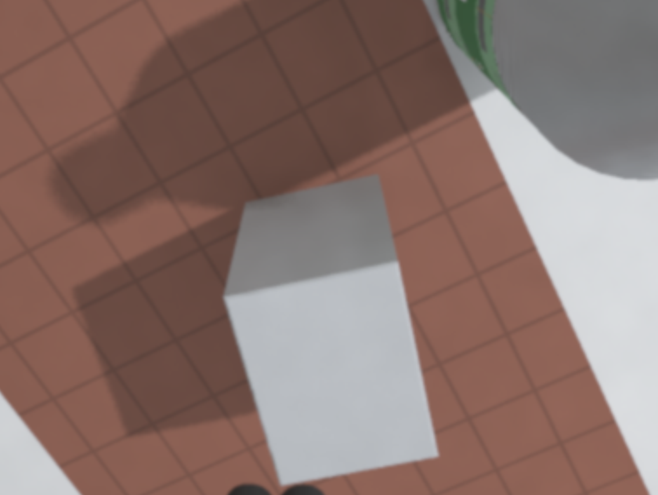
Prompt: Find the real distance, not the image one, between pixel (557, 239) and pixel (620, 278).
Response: Approx. 1.3 inches

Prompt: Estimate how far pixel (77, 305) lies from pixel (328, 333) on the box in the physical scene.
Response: Approx. 5.6 inches

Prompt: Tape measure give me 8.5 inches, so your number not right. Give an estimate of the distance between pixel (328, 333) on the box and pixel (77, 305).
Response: 8.5 inches

